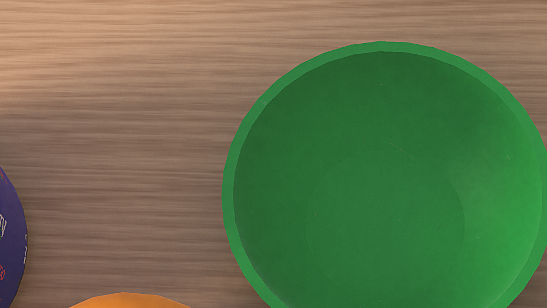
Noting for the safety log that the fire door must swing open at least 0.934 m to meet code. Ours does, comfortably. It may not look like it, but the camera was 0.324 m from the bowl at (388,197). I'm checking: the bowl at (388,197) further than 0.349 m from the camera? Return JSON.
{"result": false}
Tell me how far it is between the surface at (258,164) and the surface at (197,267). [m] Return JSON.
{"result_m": 0.031}
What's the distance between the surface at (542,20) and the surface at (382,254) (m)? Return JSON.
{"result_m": 0.075}
